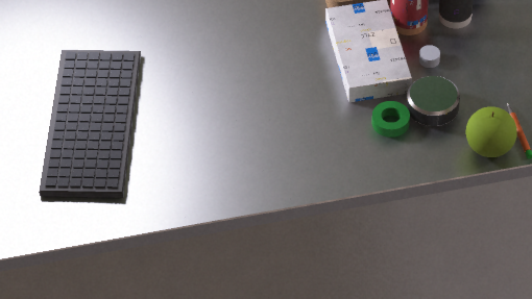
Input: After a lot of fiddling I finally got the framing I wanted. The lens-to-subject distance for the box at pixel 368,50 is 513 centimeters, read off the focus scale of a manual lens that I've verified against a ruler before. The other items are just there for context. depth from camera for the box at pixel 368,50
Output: 513 centimeters
